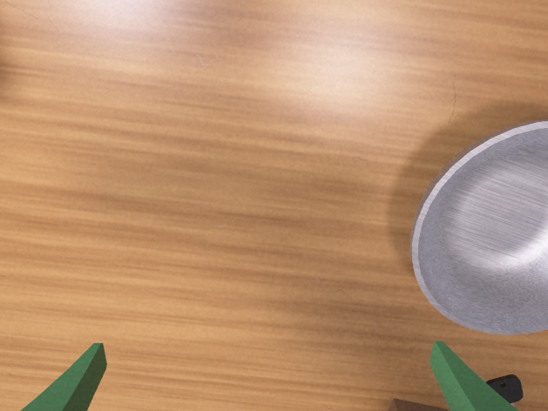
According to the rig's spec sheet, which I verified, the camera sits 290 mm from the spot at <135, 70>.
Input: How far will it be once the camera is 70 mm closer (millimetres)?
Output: 220 mm
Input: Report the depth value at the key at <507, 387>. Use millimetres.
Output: About 385 mm
